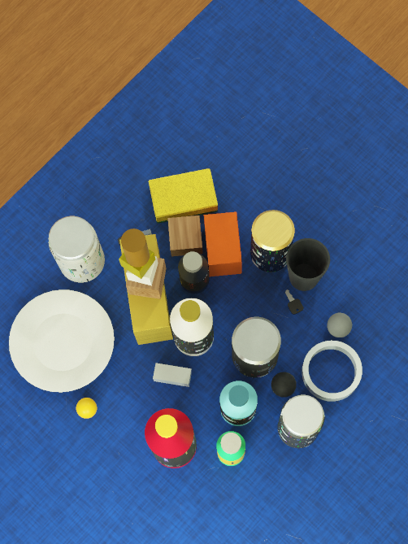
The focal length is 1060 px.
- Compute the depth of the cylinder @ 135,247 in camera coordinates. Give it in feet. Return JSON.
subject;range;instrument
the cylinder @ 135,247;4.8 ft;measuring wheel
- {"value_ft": 4.8}
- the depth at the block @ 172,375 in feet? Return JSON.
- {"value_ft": 5.5}
